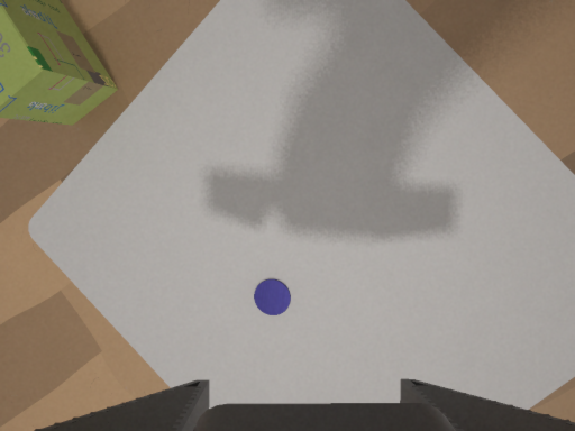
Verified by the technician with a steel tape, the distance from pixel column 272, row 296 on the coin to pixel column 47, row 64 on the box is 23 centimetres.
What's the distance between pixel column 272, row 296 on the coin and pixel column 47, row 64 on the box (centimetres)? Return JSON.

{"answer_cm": 23}

